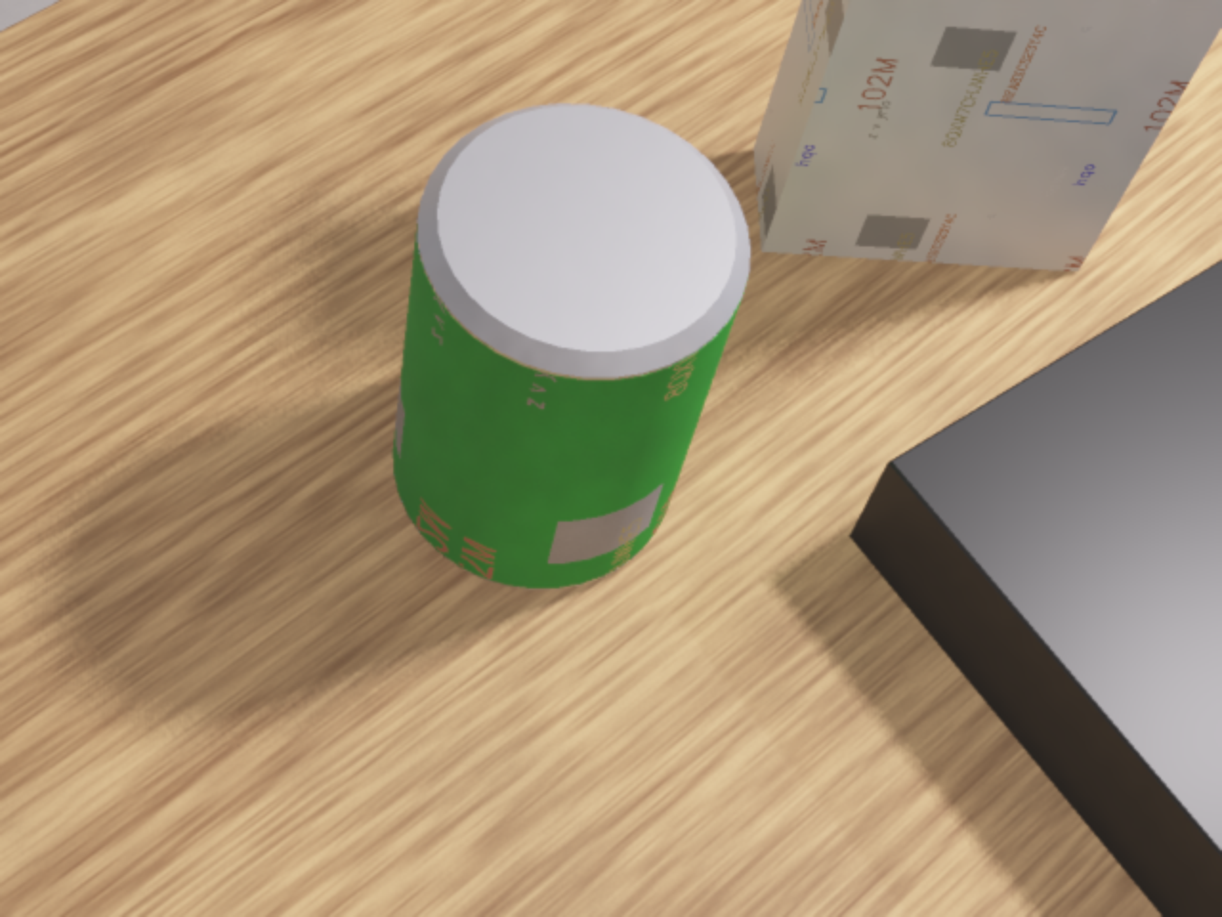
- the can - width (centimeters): 7.1
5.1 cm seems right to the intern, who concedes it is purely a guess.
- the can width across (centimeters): 7.1
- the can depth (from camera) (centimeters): 43.6
